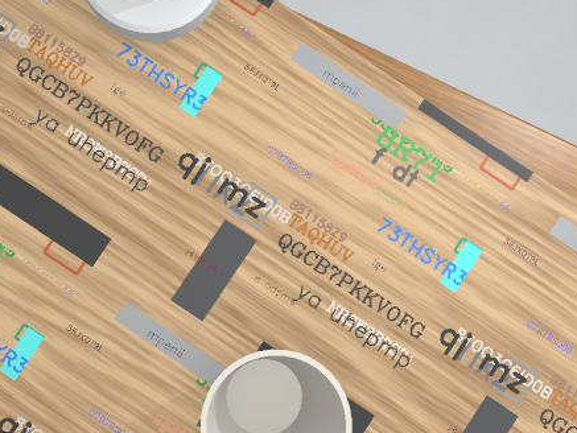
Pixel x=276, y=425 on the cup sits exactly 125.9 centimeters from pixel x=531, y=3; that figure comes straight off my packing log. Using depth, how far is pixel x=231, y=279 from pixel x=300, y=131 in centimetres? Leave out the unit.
10.2

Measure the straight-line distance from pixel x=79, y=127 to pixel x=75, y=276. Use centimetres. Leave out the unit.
9.3

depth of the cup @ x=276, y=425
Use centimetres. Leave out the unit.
44.8

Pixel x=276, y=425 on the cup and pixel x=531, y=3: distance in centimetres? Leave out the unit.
125.9

